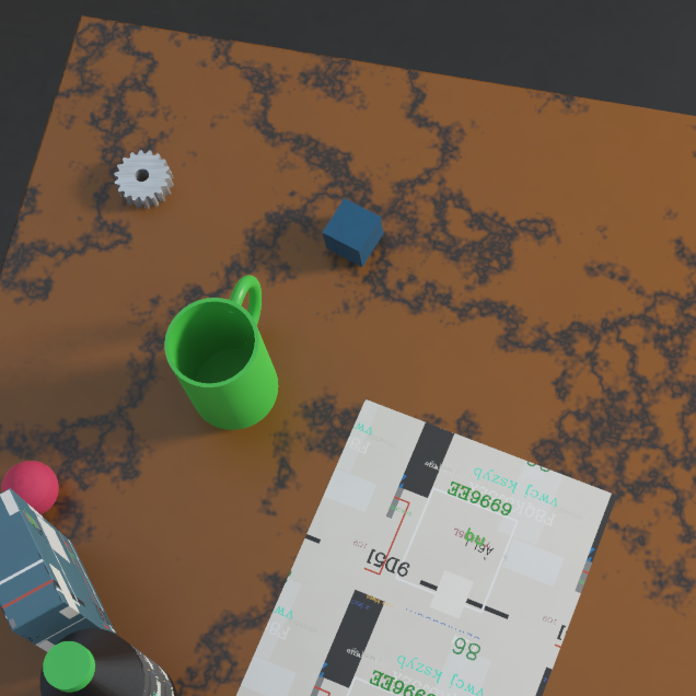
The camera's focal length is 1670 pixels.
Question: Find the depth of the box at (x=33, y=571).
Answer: 1.117m.

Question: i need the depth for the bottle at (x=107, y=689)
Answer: 1.097m.

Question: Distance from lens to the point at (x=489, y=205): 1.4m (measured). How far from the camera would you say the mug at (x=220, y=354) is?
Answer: 1.374m.

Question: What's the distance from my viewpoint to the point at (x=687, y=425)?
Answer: 1.324m.

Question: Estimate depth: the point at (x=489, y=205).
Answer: 1.4m.

